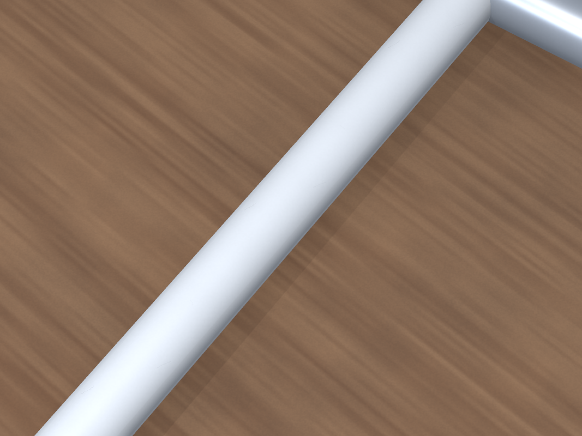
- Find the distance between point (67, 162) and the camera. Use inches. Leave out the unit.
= 29.1
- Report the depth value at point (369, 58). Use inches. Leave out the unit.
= 30.2
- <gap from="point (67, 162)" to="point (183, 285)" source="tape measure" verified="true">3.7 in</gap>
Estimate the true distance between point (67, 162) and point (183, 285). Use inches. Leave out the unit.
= 3.7
